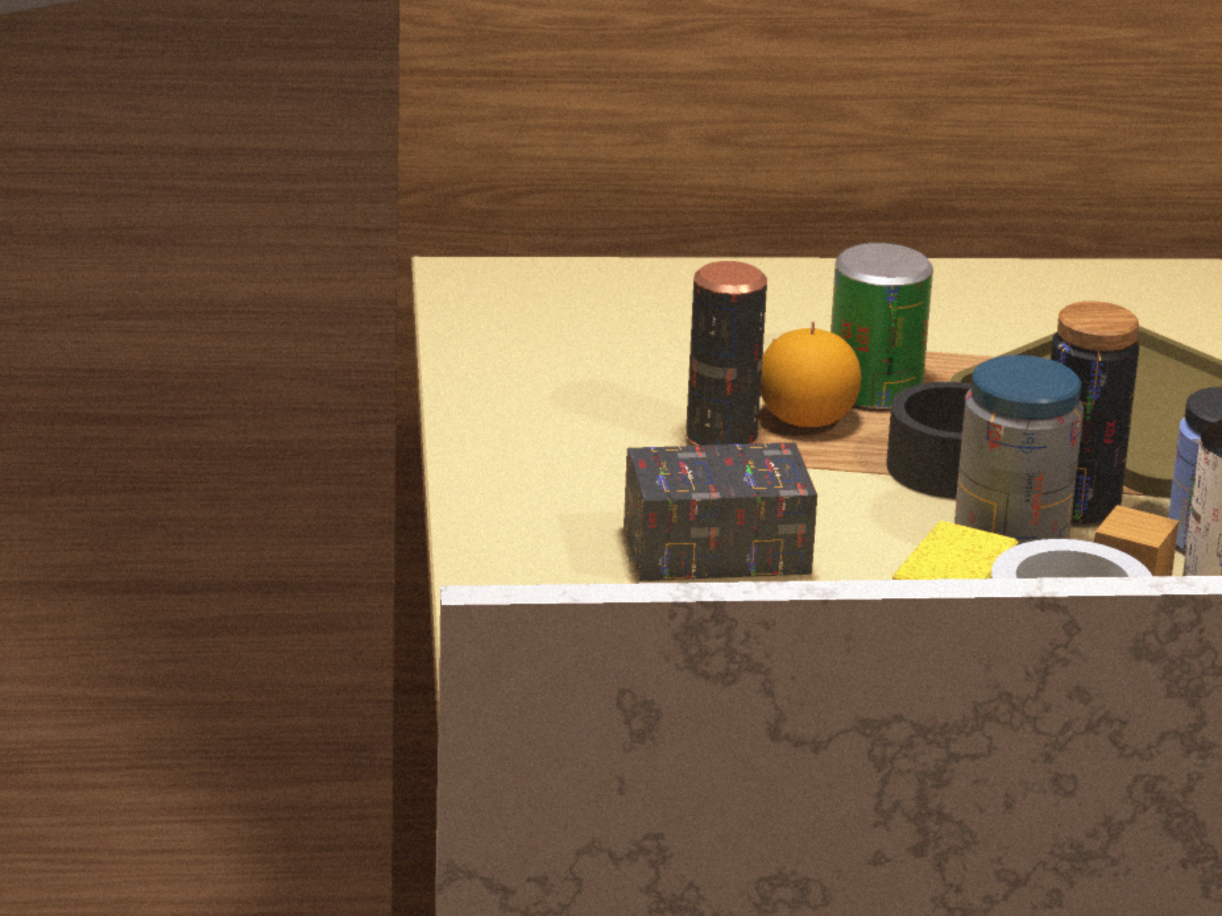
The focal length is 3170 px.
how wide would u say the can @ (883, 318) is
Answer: around 0.07 metres
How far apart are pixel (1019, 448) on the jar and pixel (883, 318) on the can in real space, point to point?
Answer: around 0.25 metres
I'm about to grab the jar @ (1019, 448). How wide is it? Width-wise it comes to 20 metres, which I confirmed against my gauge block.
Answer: I think there's been a mix-up: it looks like 0.08 metres, not 20 metres.
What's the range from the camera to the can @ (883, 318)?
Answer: around 2.37 metres
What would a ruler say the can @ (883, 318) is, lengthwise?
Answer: around 0.12 metres
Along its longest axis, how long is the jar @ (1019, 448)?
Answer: around 0.13 metres
